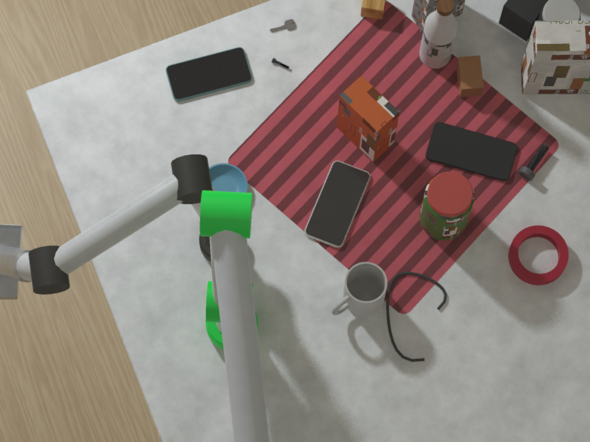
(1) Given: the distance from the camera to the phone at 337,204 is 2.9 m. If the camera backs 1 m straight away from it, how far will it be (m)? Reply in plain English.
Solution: That comes to 3.9 m.
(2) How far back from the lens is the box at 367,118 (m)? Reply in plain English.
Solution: The depth is 2.8 m.
